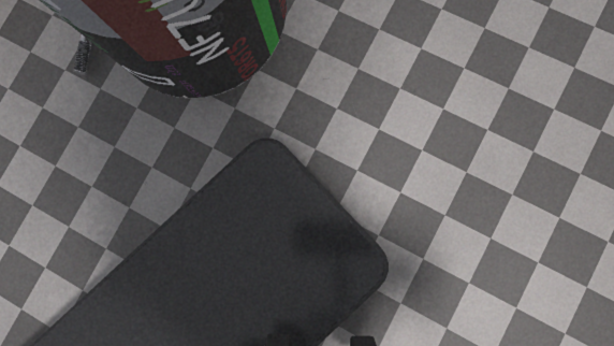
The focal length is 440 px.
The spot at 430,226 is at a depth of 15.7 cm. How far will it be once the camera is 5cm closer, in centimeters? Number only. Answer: 10.7
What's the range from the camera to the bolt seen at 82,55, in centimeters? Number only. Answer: 16.9
